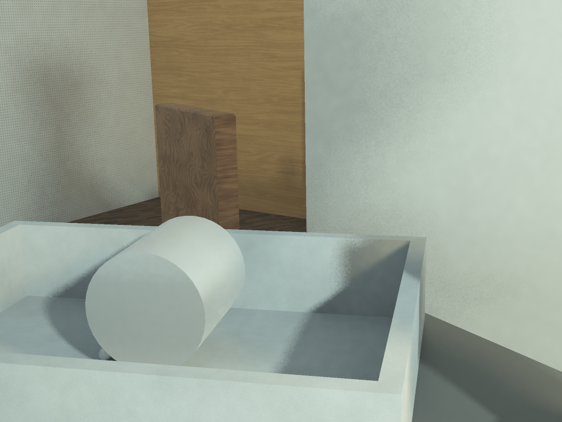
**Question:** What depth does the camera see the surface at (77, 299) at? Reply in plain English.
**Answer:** The surface at (77, 299) sits about 75.4 cm away.

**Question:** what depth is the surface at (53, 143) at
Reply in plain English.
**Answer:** Roughly 437.4 cm.

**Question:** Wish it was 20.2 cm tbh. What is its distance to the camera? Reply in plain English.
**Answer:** About 437.4 cm from the camera.

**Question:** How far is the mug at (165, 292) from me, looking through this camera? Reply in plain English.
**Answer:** About 54.2 cm.

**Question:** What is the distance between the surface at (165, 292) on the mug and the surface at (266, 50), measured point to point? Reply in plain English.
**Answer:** Roughly 397.8 cm in a straight line.

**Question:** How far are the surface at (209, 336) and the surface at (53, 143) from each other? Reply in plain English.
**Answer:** roughly 394.1 cm

